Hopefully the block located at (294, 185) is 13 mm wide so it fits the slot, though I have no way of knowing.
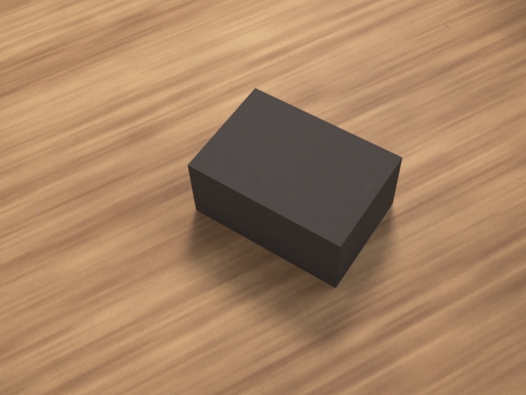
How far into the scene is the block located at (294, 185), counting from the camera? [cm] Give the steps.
True size ≈ 7.0 cm
Opposite edges: (213, 135), (376, 227)
Apparent size = √((376 − 213)² + (227 − 135)²) = 187 px
Focal length ≈ 740 px
Depth = focal length × true size ÷ apparent size = 740 × 7.0 ÷ 187 = 27.7 cm
